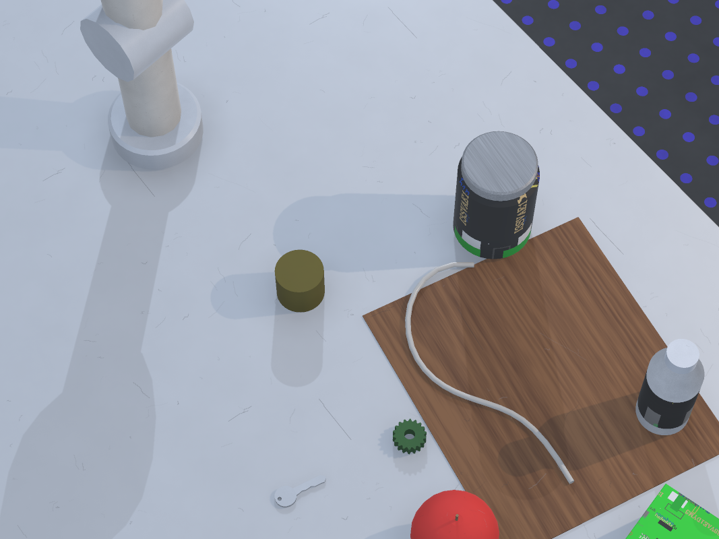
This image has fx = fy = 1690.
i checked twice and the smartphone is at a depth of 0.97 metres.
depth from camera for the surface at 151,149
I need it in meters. 1.78 metres
